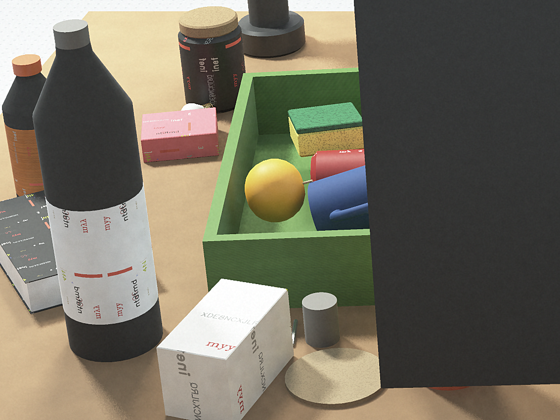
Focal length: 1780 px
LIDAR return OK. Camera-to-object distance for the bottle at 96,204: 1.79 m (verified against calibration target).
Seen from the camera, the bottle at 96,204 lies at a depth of 1.79 m.
